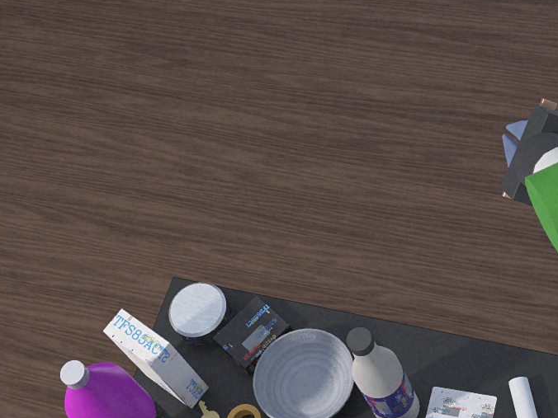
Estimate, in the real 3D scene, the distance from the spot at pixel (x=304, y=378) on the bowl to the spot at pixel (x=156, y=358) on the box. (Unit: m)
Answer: 0.22 meters.
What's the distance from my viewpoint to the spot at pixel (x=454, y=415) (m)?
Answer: 1.67 meters.
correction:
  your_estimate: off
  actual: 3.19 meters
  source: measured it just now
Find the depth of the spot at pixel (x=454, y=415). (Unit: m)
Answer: 3.19 meters.
